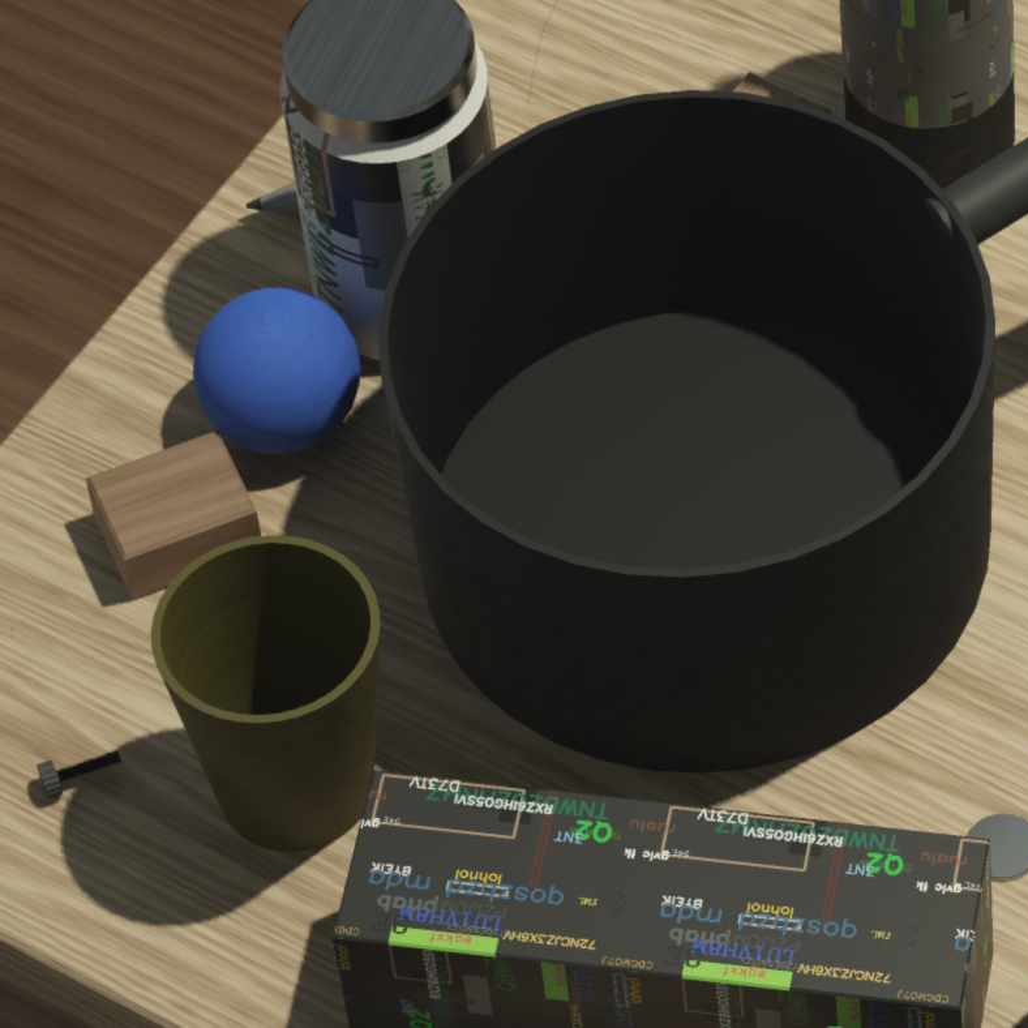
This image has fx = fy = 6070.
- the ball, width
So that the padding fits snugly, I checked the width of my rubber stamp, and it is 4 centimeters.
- 6 centimeters.
